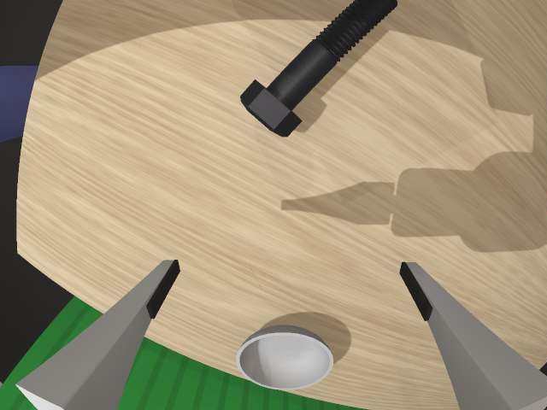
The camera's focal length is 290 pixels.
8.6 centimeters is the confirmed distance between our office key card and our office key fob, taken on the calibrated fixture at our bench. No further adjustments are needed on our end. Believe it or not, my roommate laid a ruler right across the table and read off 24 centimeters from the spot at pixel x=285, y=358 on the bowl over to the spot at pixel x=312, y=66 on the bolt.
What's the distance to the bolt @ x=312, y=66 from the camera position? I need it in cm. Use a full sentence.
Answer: Along the camera's viewing axis, the bolt @ x=312, y=66 is 13.9 centimeters out.
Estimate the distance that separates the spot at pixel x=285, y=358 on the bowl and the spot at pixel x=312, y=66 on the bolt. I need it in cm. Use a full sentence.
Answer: Between the spot at pixel x=285, y=358 on the bowl and the spot at pixel x=312, y=66 on the bolt, the distance is 24 centimeters.
